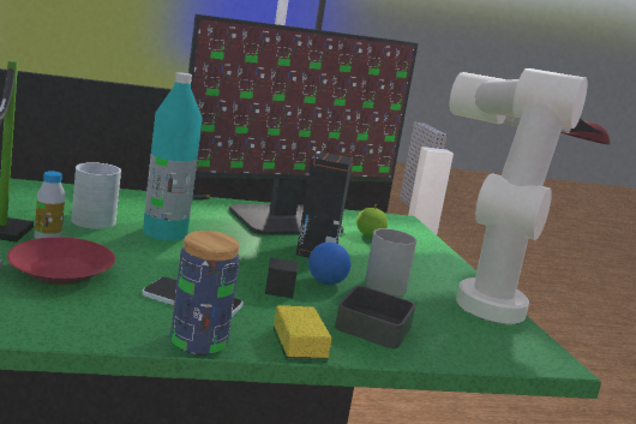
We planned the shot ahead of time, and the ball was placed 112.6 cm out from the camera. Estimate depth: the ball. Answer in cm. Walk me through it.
Distance from the camera = 112.6 cm, as given
There's nothing to calculate: the depth is 112.6 cm.
